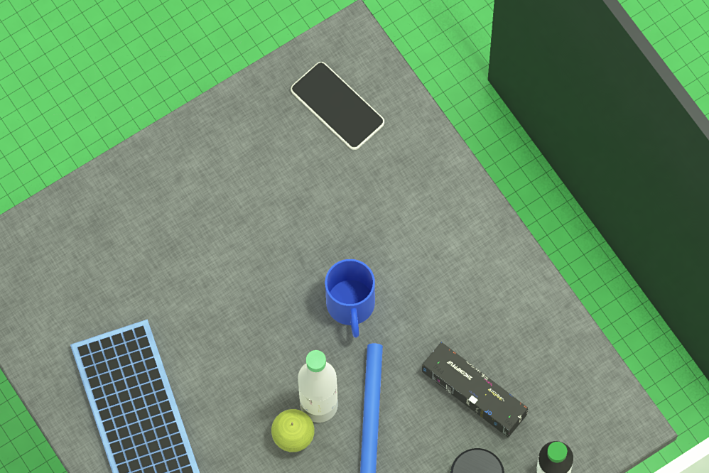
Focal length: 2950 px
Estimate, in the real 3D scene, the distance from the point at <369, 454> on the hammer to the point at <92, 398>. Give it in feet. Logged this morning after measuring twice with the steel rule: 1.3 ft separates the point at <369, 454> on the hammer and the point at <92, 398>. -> Using the given value, 1.3 ft.
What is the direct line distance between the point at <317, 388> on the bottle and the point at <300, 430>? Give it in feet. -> Straight line: 0.3 ft.
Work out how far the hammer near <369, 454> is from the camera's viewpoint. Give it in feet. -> The camera is 13.4 ft from the hammer near <369, 454>.
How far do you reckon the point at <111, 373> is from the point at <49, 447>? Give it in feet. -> Straight line: 2.2 ft.
